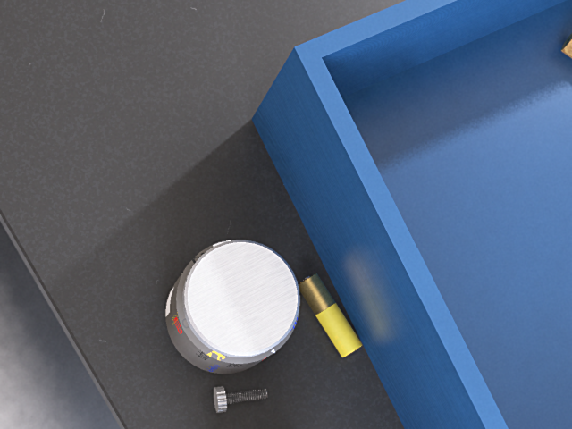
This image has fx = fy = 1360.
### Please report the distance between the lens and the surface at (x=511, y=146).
1.103 metres

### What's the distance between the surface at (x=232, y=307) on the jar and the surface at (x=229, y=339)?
0.022 metres

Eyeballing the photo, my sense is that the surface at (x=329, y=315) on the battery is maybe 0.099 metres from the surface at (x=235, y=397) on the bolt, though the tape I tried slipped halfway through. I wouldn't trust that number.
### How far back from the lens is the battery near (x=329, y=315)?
1.028 metres

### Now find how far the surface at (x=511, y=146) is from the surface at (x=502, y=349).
0.166 metres

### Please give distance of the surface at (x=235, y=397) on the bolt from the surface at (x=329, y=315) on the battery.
0.094 metres

